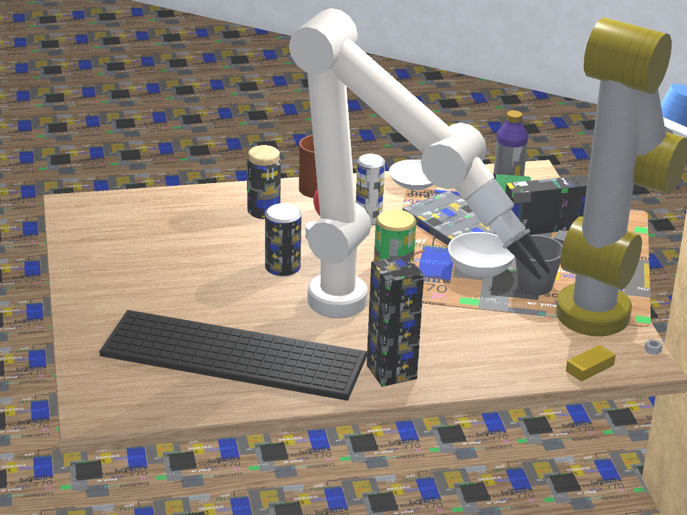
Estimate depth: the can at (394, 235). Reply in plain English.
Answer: It's roughly 2.86 meters from the lens.
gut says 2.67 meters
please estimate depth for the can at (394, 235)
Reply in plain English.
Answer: Maybe 2.86 meters.
